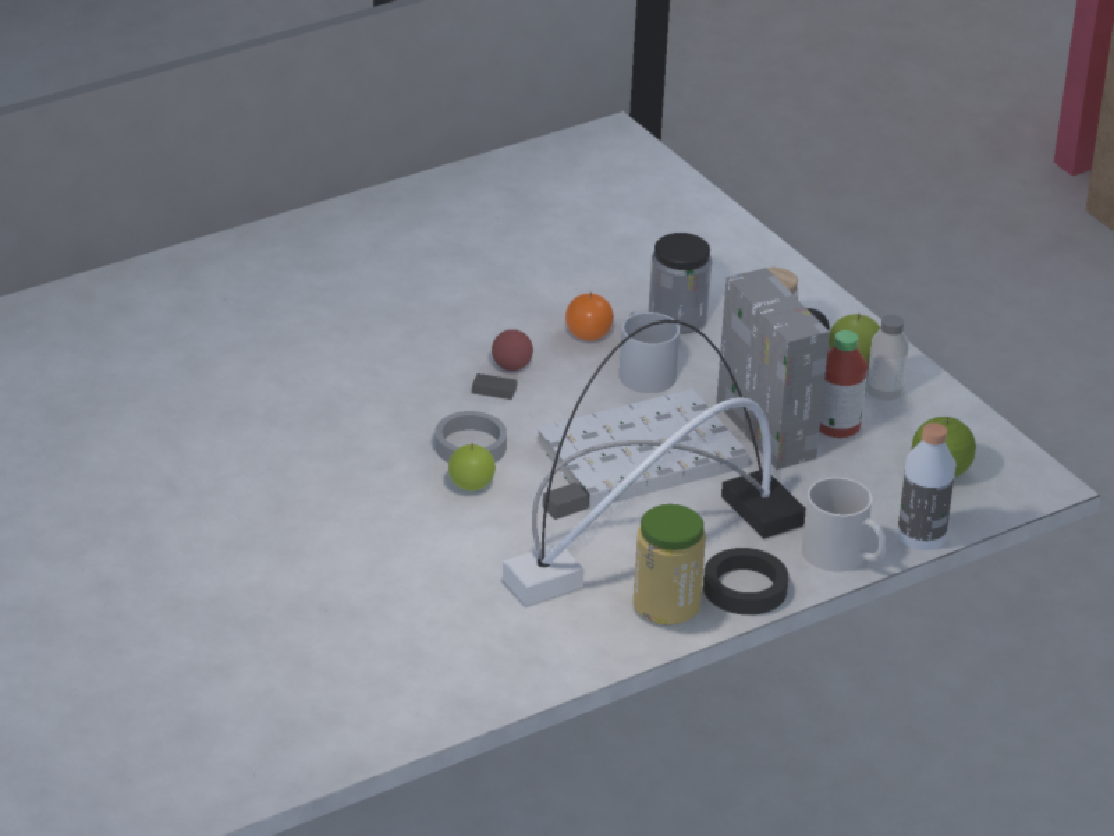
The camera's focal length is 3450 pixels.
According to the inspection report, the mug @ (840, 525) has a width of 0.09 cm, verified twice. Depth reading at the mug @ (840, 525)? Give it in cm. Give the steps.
0.09 cm can't be right, so I'll go by the picture.
Physical span ≈ 9.1 cm
Endpoints: (805, 523), (877, 523)
Apparent span = 877 − 805 = 72 px
Distance = focal length × physical span ÷ apparent span = 3450 × 9.1 ÷ 72 = 436.0 cm
